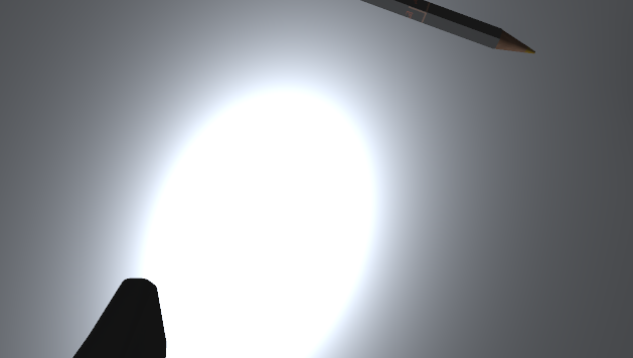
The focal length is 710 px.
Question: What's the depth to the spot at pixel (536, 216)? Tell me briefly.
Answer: Somewhere near 32.4 cm.

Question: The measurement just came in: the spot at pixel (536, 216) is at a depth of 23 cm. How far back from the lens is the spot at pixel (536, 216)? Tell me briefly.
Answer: 23 cm.

